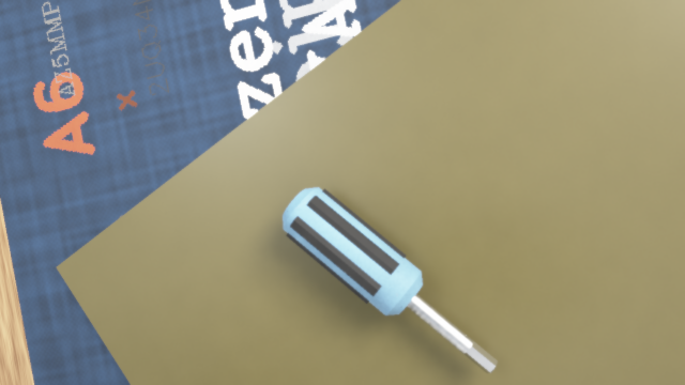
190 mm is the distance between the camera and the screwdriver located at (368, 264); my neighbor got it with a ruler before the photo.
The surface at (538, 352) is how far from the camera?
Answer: approx. 200 mm
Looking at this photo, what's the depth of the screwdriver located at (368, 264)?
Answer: 190 mm
